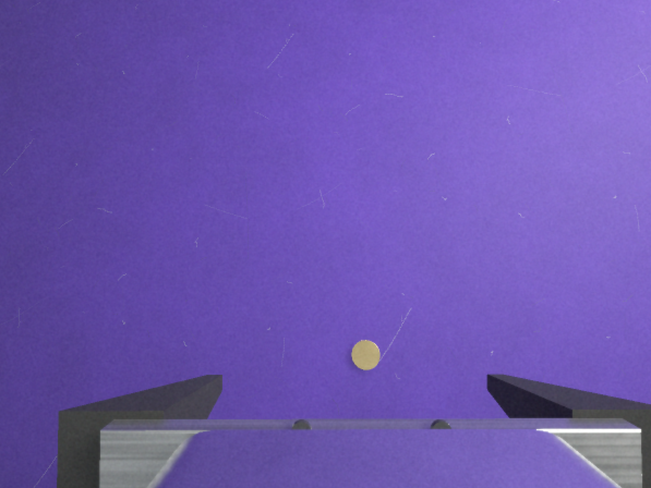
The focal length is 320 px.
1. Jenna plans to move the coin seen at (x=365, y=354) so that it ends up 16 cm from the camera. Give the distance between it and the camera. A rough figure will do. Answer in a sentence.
Seen from the camera, the coin seen at (x=365, y=354) lies at a depth of 27 cm.
